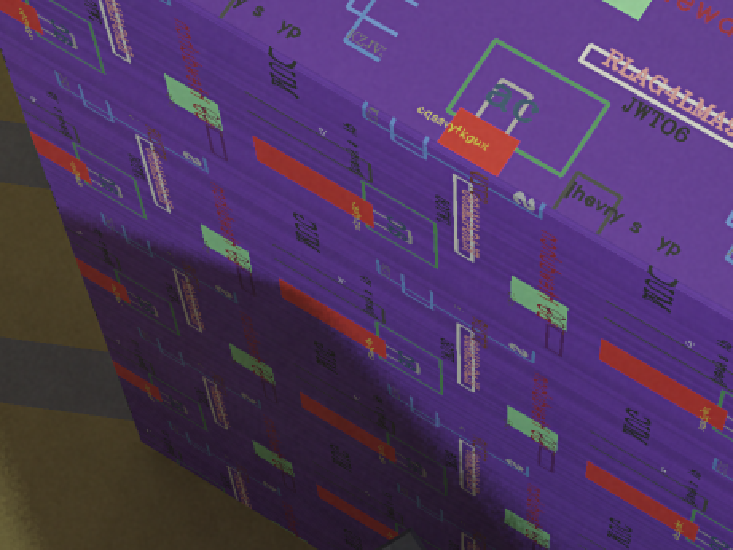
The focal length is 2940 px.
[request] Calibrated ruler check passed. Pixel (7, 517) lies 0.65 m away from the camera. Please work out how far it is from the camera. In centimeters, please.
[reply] 65
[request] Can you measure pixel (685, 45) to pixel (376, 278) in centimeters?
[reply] 7.9
